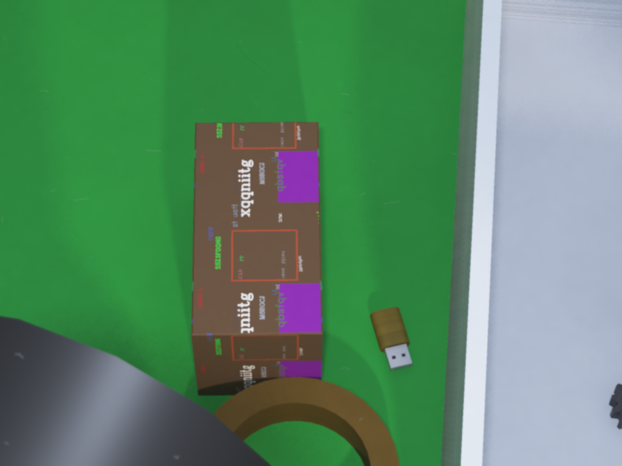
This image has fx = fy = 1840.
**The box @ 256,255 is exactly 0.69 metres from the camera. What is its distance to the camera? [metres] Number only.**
0.69

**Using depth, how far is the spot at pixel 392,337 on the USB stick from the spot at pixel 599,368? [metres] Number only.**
0.083

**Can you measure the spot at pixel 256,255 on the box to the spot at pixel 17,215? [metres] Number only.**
0.125

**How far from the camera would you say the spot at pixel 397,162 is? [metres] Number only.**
0.775

